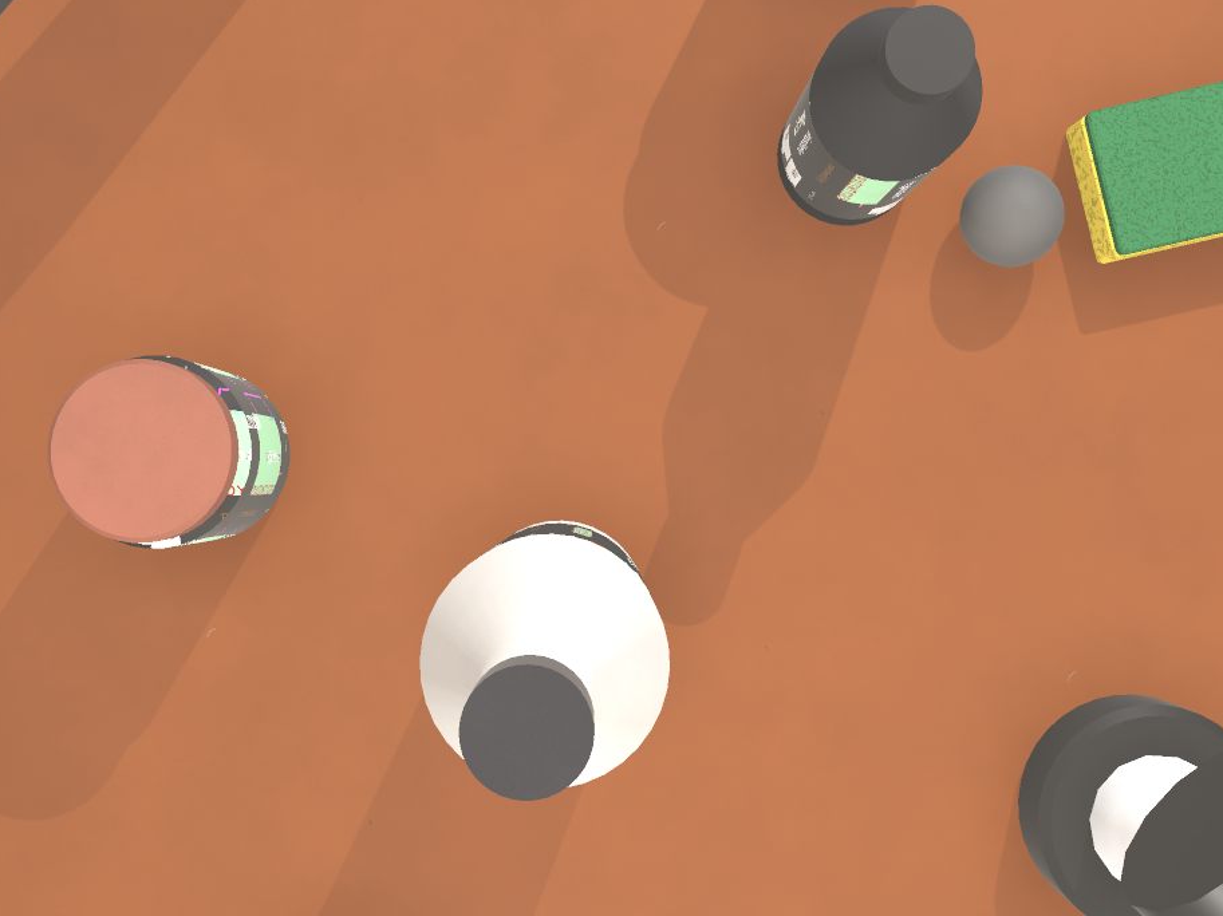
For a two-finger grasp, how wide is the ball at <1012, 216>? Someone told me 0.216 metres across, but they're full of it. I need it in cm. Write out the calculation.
Depth ≈ 57.8 cm
Opposite edges: (961, 216), (1064, 216)
Apparent size = 1064 − 961 = 103 px
Focal length ≈ 1390 px
Actual size = depth × apparent size / focal length = 57.8 × 103 / 1390 = 4.3 cm
